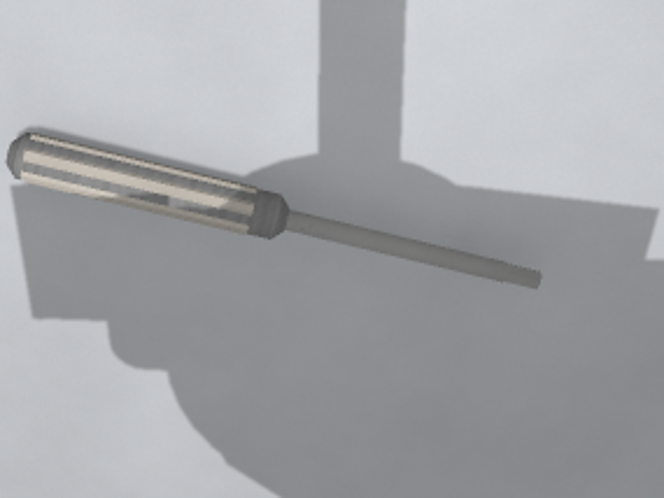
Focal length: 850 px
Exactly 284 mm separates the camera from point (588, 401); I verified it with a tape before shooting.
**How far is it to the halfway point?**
142 mm

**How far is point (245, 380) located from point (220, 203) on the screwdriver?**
77 mm

